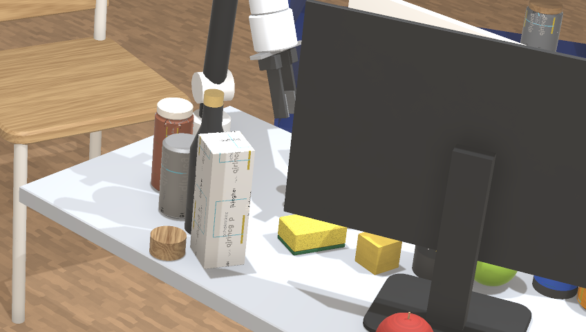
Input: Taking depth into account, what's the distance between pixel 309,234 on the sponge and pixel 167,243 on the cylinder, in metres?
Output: 0.22 metres
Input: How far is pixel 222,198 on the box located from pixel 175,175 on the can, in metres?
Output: Close to 0.16 metres.
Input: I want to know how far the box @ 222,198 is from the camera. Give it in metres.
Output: Close to 2.12 metres.
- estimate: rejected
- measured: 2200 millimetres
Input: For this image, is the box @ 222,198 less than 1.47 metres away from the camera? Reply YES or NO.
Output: NO
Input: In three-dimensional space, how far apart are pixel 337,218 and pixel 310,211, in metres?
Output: Straight line: 0.04 metres.
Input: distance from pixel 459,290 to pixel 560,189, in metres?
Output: I get 0.21 metres.
